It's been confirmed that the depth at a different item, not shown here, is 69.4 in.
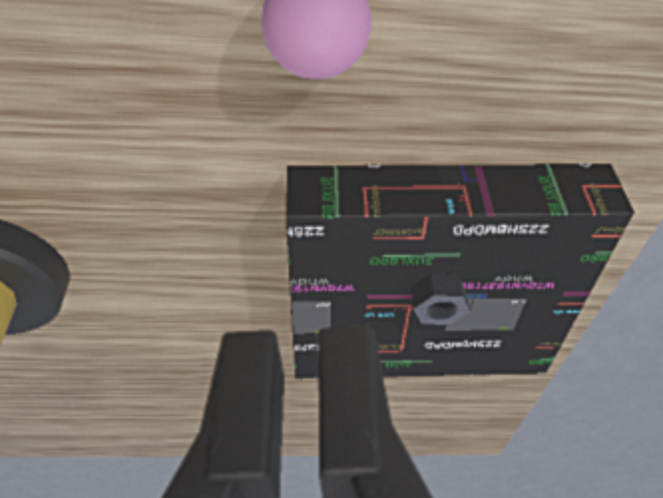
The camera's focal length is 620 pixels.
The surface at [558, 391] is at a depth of 90.8 in.
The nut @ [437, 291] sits 12.2 in from the camera.
